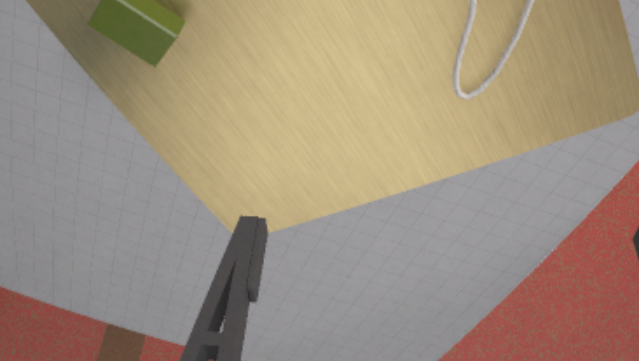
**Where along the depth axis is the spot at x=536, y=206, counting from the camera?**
52.3 cm from the camera.

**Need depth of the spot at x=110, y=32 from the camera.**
Approximately 40.1 cm.

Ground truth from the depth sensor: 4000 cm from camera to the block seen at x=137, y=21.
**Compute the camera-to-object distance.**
About 39.4 cm, going by the photo. Is 4000 cm a typo?

